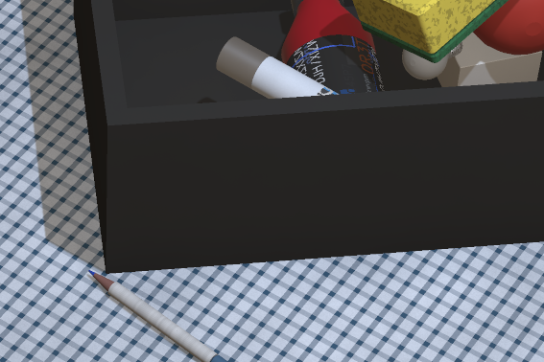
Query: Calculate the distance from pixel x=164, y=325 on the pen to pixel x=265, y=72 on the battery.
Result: 0.15 meters
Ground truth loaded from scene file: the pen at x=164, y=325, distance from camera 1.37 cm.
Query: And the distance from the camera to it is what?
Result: That 1.37 cm doesn't fit this picture. I'd estimate 1.37 meters.
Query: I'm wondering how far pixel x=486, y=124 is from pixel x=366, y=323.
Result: 0.13 meters
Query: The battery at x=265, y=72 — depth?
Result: 1.4 meters
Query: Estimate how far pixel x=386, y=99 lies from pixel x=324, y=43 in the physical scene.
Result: 0.12 meters
